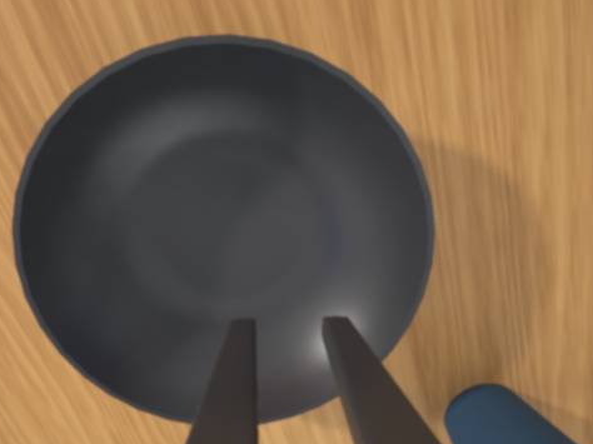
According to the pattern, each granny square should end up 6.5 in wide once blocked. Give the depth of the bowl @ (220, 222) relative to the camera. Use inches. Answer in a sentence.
I'd estimate 8.4 in.
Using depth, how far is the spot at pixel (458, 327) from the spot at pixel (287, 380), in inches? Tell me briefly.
Roughly 4.5 in in a straight line.
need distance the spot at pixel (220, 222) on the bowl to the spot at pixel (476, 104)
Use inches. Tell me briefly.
Around 5.7 in.
